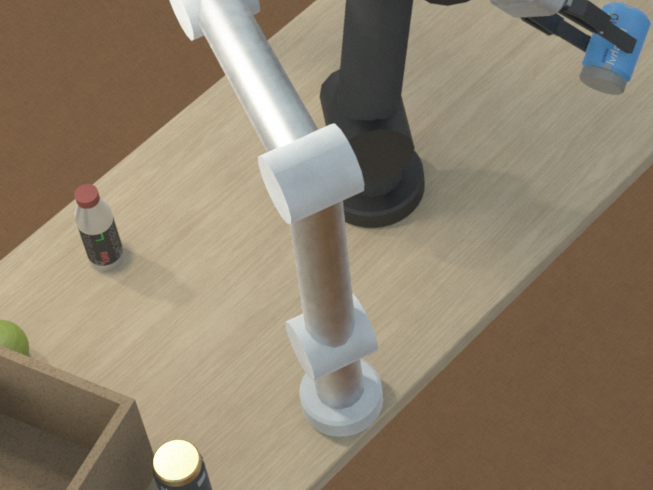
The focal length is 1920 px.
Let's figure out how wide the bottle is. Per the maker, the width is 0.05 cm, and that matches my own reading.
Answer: 0.05 cm can't be right. It looks like about 0.05 metres.
